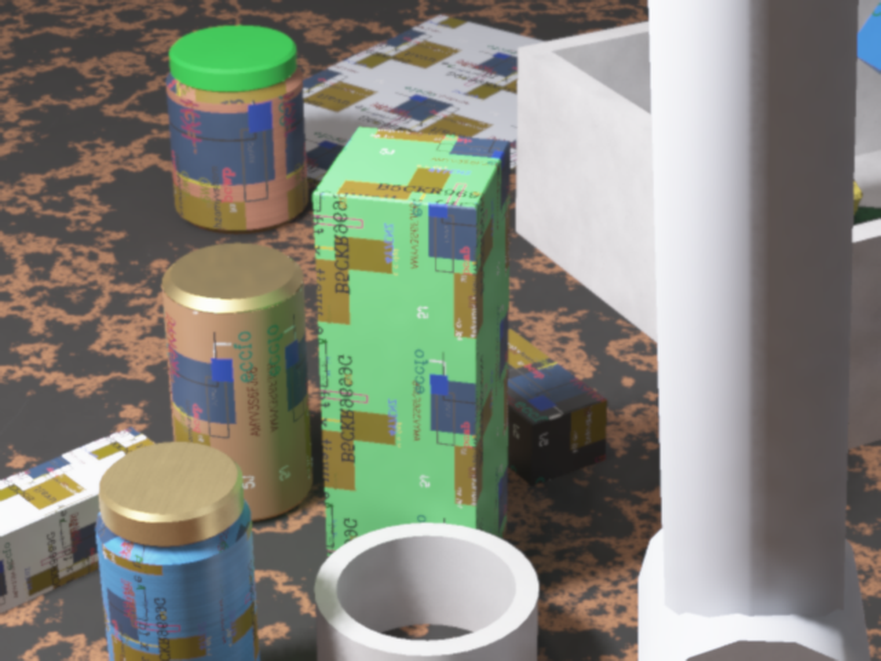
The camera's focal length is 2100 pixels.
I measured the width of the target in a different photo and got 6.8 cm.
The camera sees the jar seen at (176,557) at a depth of 80.8 cm.
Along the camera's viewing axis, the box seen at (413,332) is 88.2 cm out.
